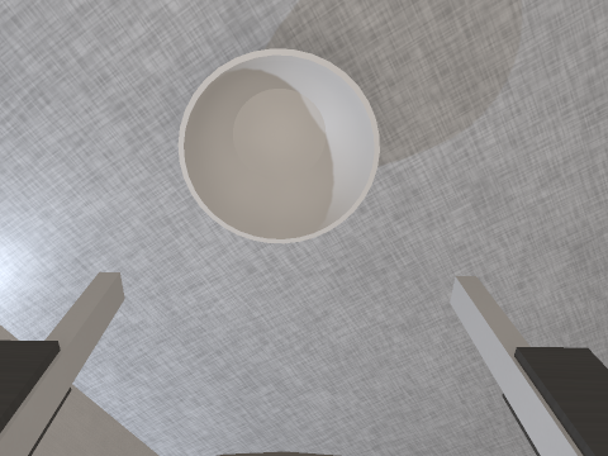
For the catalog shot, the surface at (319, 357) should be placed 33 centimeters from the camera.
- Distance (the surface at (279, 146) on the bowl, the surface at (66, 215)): 16 centimeters
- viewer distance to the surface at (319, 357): 36 centimeters
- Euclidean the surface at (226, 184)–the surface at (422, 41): 14 centimeters
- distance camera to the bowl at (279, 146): 27 centimeters
